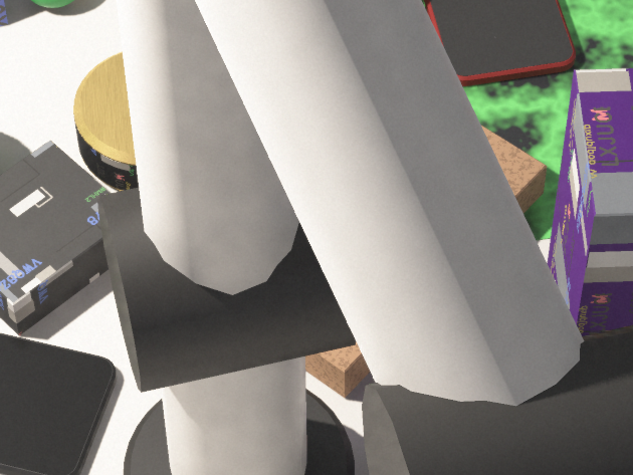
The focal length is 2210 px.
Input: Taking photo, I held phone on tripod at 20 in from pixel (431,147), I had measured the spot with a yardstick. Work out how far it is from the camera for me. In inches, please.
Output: Using the given value, 20 in.
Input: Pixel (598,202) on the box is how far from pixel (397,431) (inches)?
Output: 9.6 in
